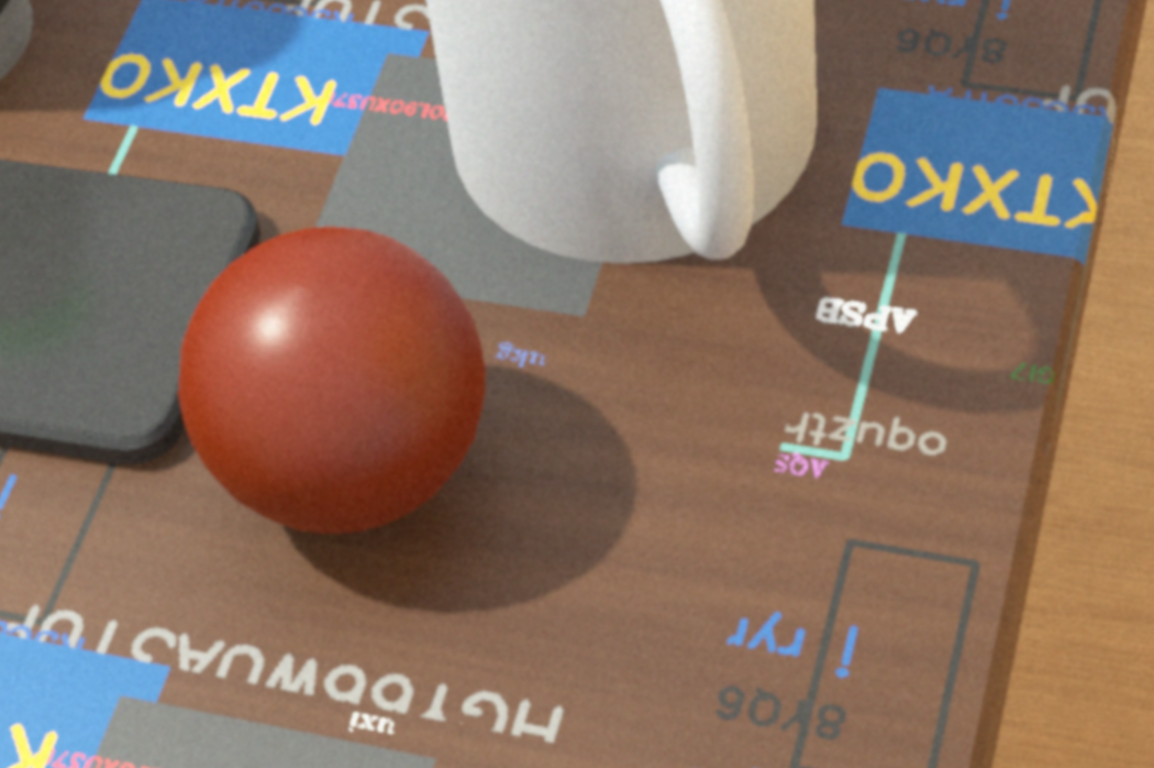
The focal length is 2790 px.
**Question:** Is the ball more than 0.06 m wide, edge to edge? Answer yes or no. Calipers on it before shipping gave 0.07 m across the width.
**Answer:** Yes.

